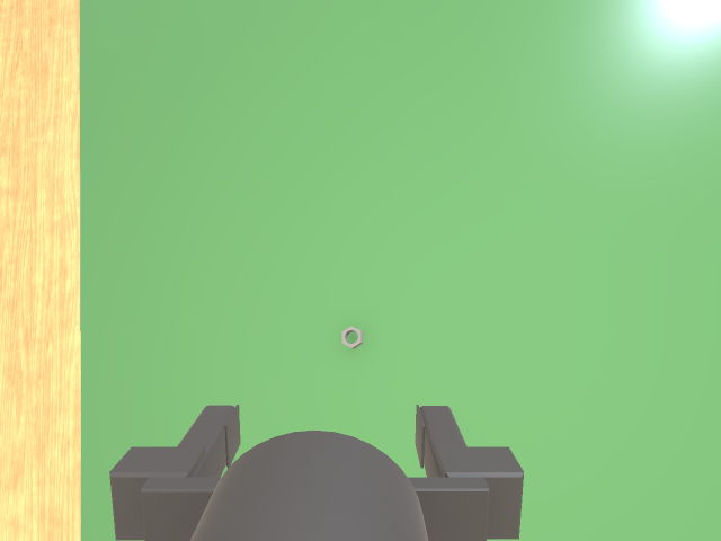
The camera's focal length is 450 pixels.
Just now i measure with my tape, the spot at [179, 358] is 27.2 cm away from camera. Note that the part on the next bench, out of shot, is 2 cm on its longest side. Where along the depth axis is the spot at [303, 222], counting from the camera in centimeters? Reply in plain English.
In camera coordinates, the spot at [303, 222] has a depth of 28.2 cm.
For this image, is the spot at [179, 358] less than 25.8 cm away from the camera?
No.
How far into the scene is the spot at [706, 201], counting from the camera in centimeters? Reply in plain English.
The spot at [706, 201] has a depth from the camera of 24.1 cm.
